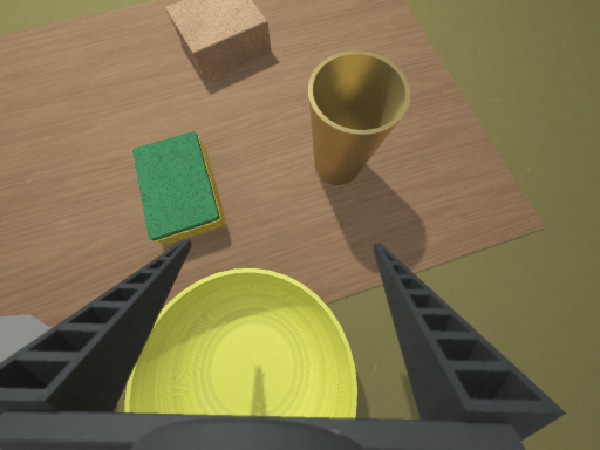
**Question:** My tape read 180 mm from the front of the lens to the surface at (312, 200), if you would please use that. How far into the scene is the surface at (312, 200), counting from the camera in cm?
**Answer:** 18cm

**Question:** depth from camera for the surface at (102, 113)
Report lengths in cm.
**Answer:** 20.1cm

